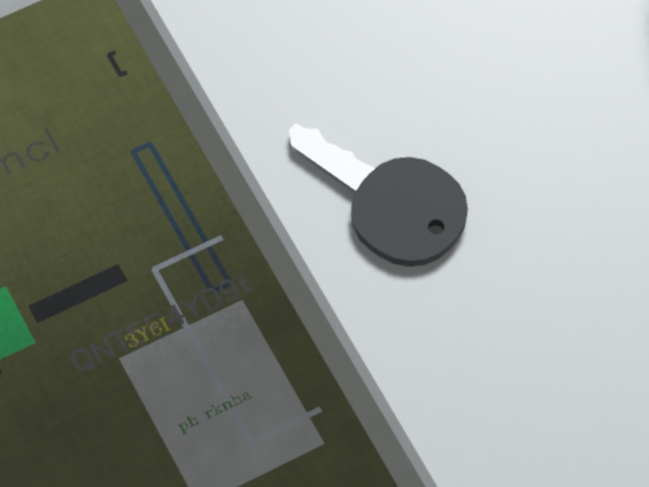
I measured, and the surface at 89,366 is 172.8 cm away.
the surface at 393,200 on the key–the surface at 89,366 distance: 107.7 cm.
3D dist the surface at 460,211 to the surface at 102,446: 105.9 cm.
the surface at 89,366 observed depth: 172.8 cm.
